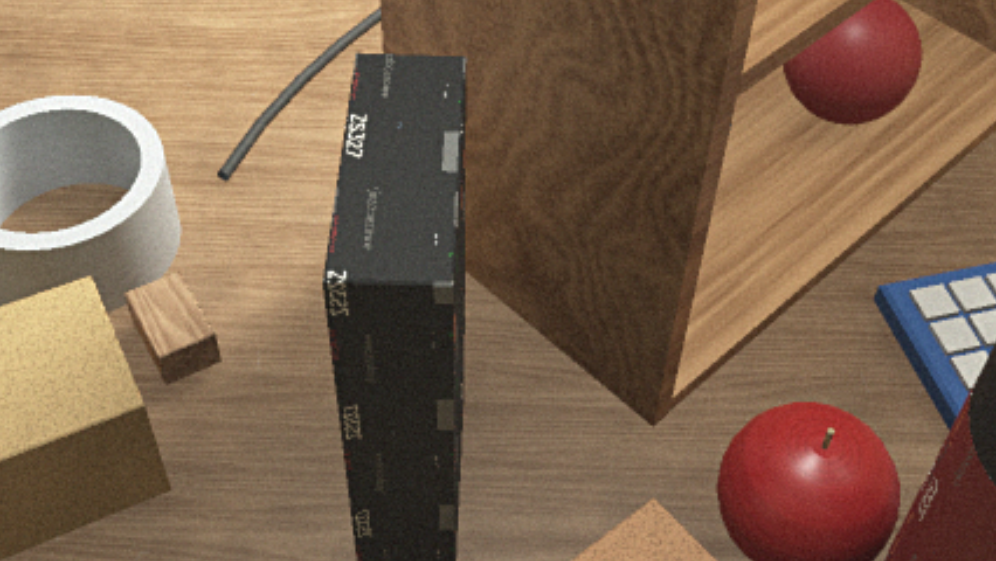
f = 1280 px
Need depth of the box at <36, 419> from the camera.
0.456 m

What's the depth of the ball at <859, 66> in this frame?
0.602 m

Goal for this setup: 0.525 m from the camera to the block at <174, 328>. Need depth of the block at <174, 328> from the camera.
0.535 m

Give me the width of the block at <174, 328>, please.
0.026 m

